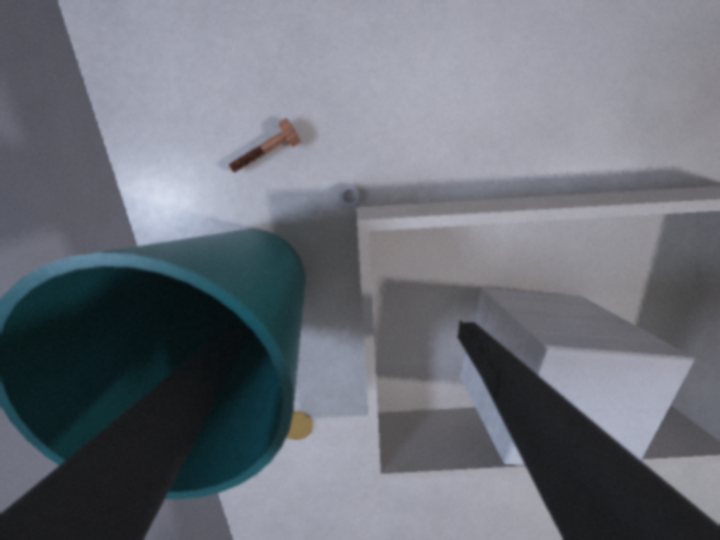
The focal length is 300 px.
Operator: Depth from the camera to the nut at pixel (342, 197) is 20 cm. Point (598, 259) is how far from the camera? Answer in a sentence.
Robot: The distance from the camera to point (598, 259) is 22 cm.
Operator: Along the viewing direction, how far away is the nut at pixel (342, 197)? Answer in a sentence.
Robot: Relative to the camera, the nut at pixel (342, 197) sits at a depth of 20 cm.
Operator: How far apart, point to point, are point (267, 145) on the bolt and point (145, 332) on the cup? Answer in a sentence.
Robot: Between point (267, 145) on the bolt and point (145, 332) on the cup, the distance is 12.9 cm.
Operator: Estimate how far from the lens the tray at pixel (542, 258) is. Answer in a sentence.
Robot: The camera sees the tray at pixel (542, 258) at a depth of 21.9 cm.
